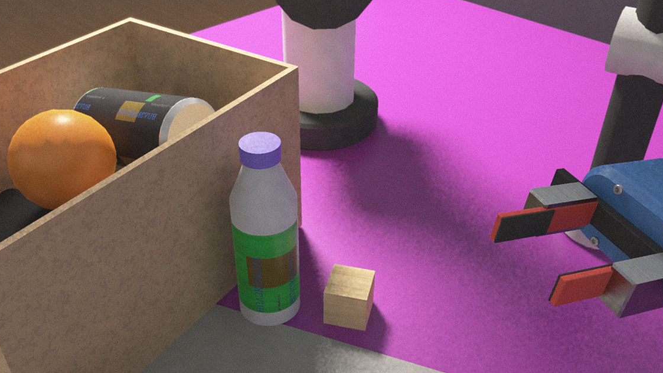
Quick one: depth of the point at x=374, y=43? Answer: approx. 1022 mm
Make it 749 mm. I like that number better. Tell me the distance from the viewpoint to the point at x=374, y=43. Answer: approx. 1022 mm
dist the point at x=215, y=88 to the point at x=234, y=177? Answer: approx. 126 mm
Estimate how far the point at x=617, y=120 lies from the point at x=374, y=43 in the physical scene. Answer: approx. 521 mm
